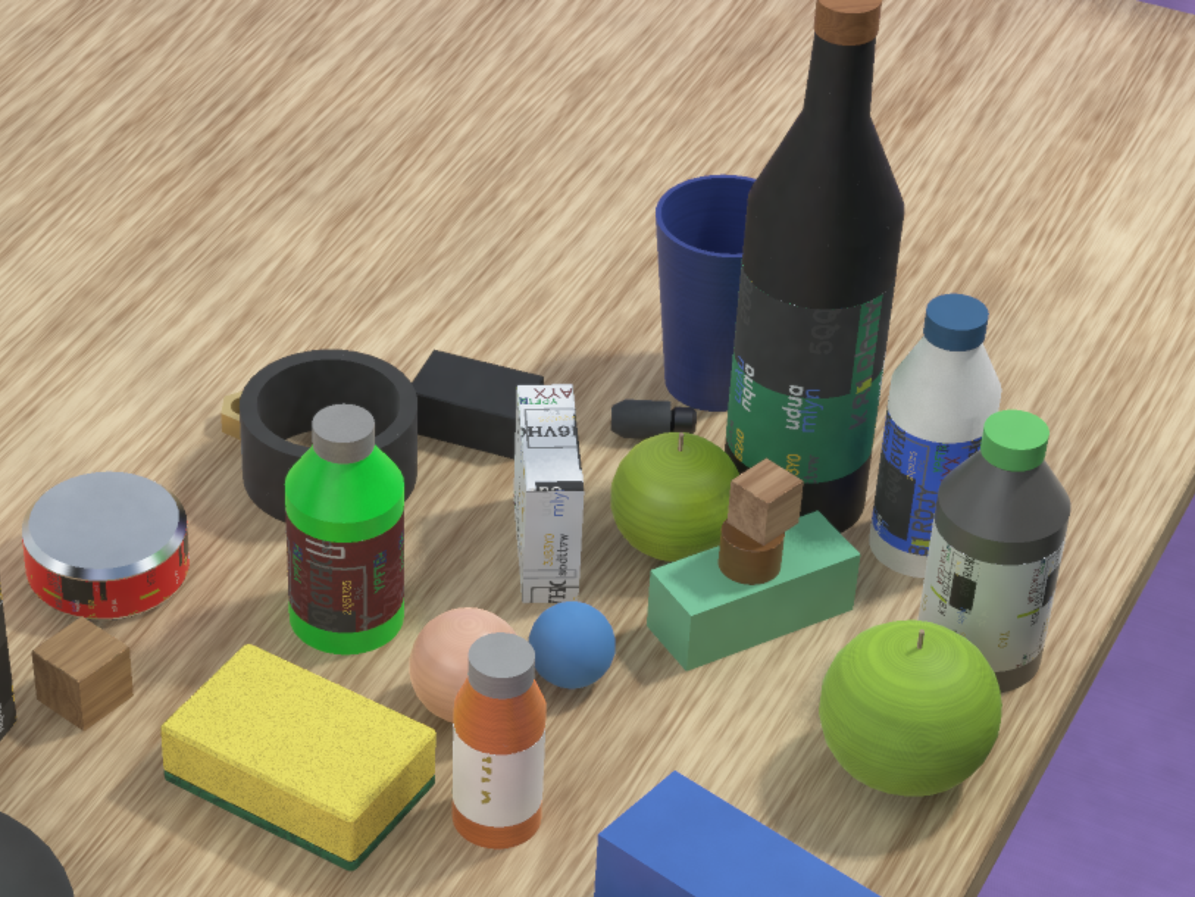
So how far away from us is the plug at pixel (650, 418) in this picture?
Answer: 1.59 metres
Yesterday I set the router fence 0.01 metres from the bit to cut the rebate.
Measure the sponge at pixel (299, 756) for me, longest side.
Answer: 0.12 metres
